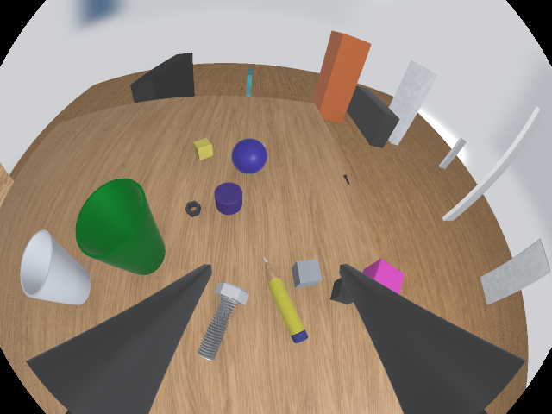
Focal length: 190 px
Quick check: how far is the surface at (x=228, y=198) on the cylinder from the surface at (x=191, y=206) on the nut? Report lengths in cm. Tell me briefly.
Looks like 6.1 centimeters.

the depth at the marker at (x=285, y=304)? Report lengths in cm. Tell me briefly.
18.7 centimeters from the camera.

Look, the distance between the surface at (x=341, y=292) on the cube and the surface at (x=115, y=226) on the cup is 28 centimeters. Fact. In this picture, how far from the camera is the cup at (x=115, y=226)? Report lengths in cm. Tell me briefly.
17.7 centimeters from the camera.

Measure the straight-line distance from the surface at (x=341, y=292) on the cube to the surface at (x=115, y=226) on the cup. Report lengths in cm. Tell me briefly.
You said it's 28 centimeters.

